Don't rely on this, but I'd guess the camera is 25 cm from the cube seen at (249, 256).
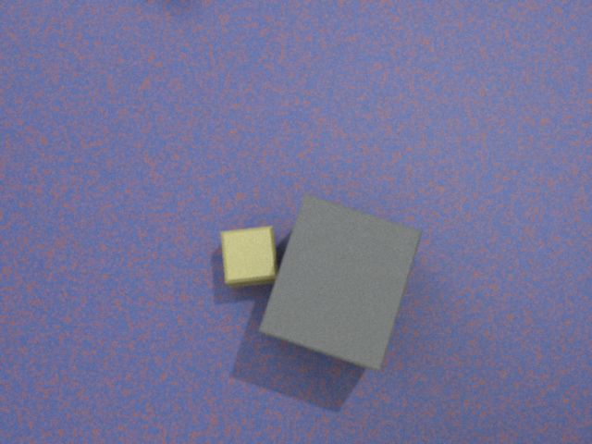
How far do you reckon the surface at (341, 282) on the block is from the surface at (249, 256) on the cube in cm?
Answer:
about 5.1 cm
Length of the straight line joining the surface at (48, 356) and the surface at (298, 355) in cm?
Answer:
about 11.8 cm
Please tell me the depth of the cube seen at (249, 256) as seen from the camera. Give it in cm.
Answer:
about 31.4 cm
